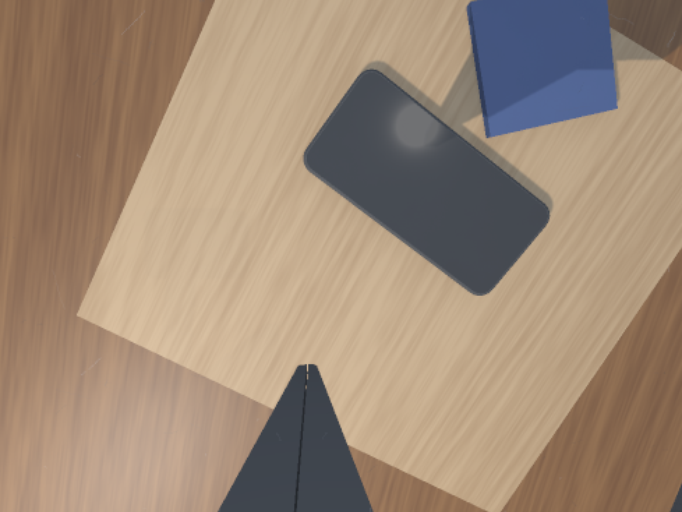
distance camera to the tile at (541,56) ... 24.2 cm
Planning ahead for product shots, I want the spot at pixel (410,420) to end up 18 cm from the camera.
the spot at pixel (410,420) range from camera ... 29.1 cm
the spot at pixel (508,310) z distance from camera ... 27.7 cm
